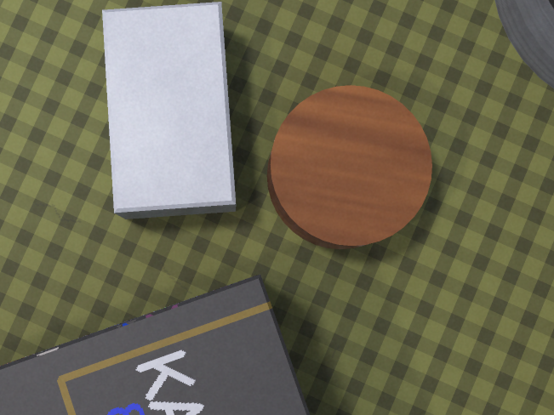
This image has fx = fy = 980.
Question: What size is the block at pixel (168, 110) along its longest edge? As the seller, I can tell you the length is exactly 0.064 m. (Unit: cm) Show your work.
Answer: Real size ~ 6.4 cm (given)
Answer: 6.4 cm
